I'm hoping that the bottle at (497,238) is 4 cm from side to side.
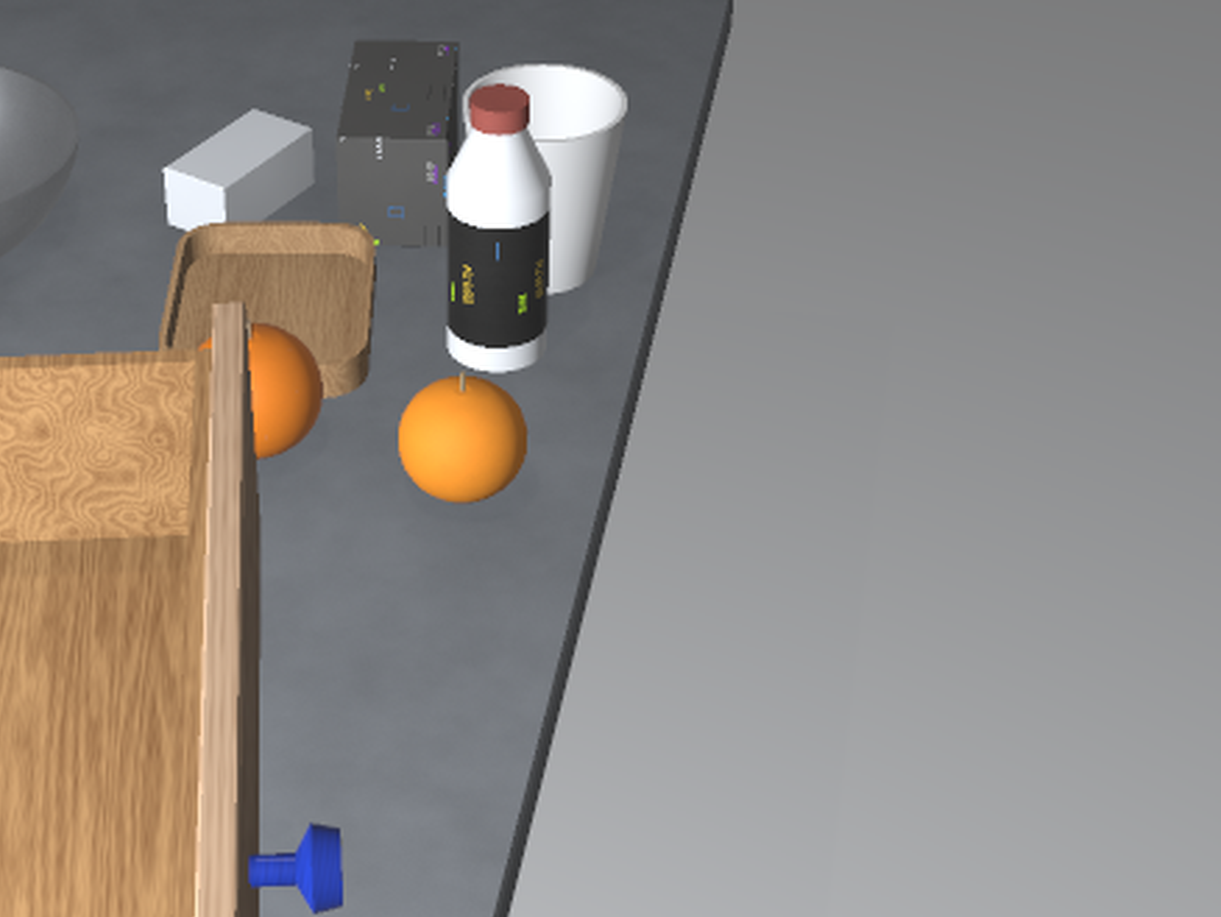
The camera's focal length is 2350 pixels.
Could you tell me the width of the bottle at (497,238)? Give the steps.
Distance from the camera ≈ 120.9 cm
Opposite edges: (447, 227), (547, 227)
Span in pixels = 547 − 447 = 100 px
True span = distance from the camera × span in pixels / focal length = 120.9 × 100 / 2350 = 5.1 cm
